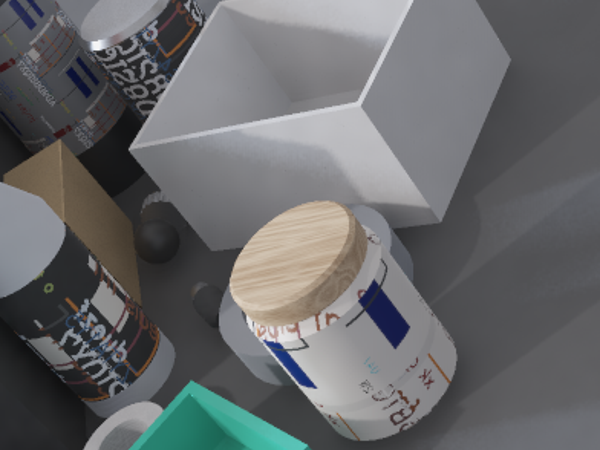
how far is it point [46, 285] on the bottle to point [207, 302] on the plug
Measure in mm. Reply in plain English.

Taking depth into account, point [46, 285] on the bottle and point [207, 302] on the plug are 95 millimeters apart.

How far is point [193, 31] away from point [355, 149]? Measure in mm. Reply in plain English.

Taking depth into account, point [193, 31] and point [355, 149] are 196 millimeters apart.

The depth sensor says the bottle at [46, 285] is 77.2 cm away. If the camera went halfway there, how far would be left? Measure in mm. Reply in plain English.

That comes to 386 millimeters.

